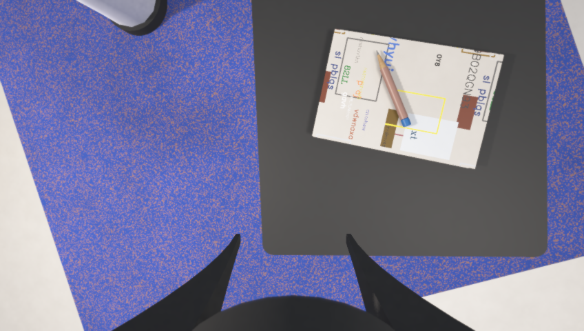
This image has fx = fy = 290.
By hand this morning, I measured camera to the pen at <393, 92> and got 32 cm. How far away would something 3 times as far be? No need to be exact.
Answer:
That comes to 96 cm.
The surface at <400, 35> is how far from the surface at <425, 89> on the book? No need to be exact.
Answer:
I get 7 cm.
